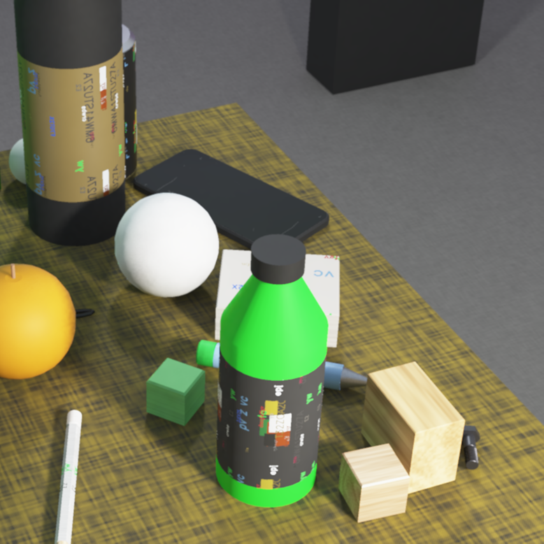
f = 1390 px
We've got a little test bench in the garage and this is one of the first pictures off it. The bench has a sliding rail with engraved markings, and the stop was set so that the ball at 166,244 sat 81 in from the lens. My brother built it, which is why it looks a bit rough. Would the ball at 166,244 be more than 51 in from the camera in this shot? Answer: Yep.
